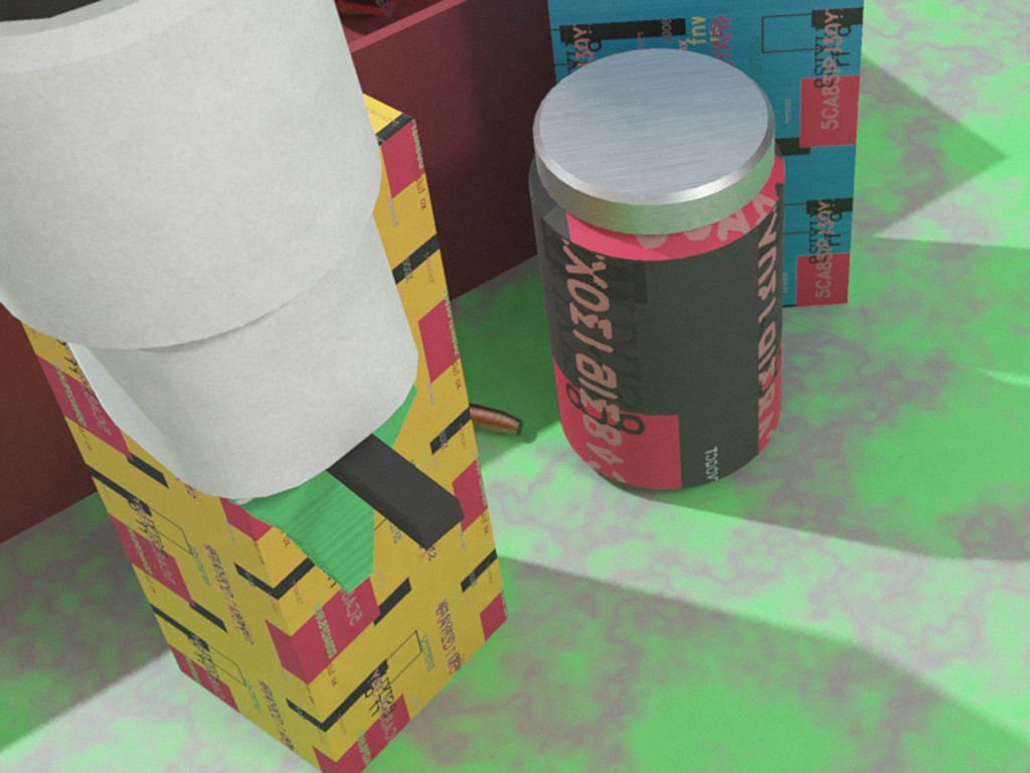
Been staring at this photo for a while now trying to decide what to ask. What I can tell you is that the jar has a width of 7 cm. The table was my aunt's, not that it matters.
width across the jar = 7 cm
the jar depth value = 47 cm
